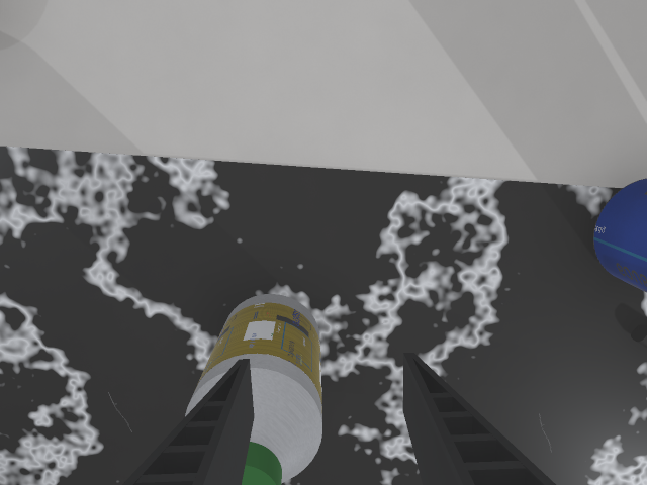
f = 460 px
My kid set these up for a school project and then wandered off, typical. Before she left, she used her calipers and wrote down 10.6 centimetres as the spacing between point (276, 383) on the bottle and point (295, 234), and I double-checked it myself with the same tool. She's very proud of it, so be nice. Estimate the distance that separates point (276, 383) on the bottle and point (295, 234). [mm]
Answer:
106 millimetres
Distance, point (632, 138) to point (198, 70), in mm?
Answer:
Approx. 259 millimetres
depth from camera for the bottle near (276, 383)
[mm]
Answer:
Approx. 202 millimetres
